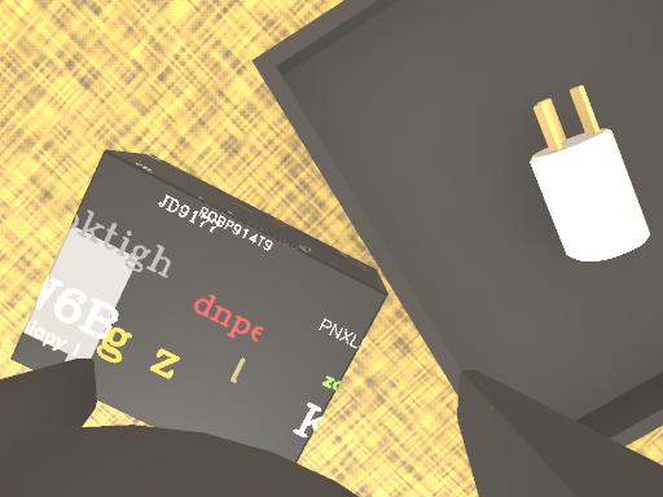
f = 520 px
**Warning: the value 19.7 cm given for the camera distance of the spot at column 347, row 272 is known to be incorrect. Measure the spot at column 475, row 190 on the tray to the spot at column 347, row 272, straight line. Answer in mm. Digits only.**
65

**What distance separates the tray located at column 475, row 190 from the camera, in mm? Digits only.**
189

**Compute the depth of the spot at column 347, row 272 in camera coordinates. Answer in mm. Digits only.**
154

